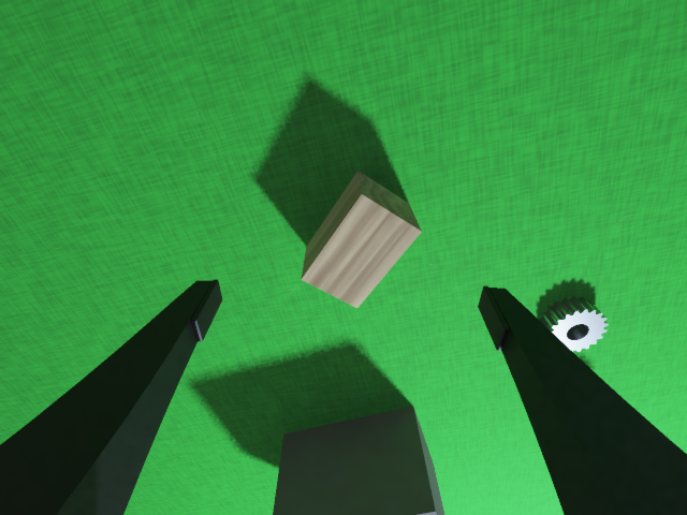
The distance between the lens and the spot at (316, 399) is 262 millimeters.
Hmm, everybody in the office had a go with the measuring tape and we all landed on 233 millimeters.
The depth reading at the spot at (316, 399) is 233 millimeters.
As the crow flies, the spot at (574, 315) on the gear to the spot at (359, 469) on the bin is 147 millimeters.
